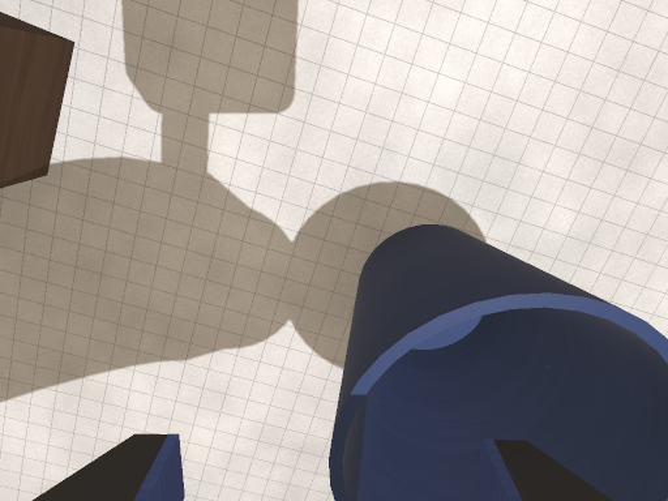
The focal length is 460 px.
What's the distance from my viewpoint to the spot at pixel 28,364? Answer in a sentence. That's 19.6 centimeters.
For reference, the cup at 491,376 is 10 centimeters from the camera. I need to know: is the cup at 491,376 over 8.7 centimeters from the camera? yep
